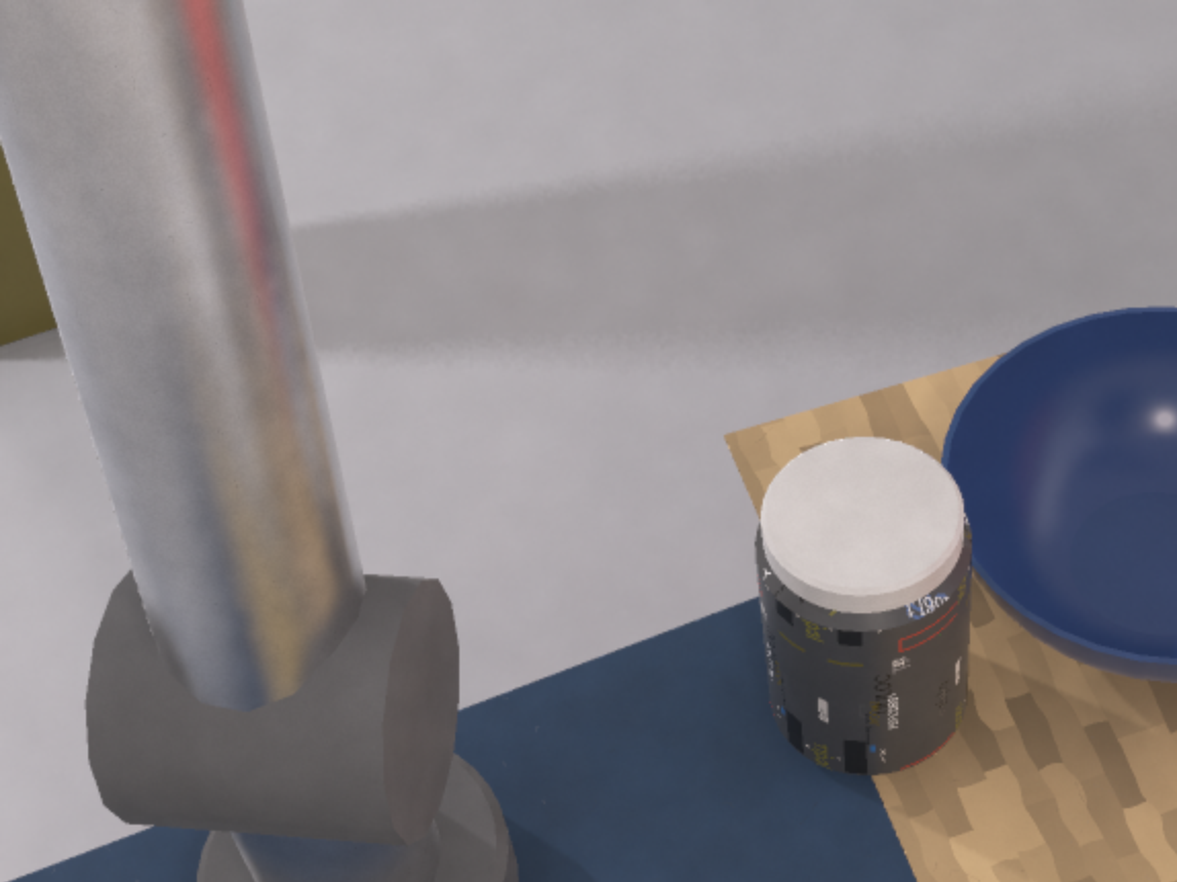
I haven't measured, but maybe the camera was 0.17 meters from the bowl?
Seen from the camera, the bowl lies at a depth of 0.964 meters.
